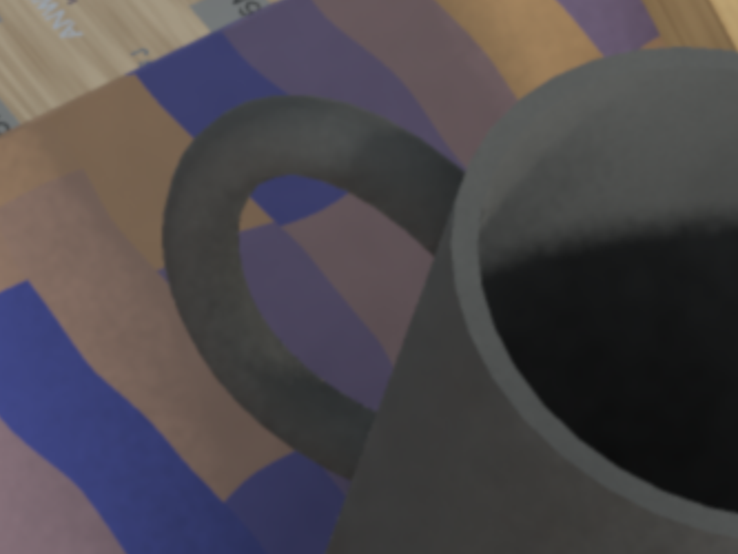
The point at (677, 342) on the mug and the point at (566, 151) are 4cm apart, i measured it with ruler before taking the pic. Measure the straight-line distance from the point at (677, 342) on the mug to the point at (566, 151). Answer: 4cm
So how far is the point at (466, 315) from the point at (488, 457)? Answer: 1.3cm
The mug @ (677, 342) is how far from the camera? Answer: 33cm
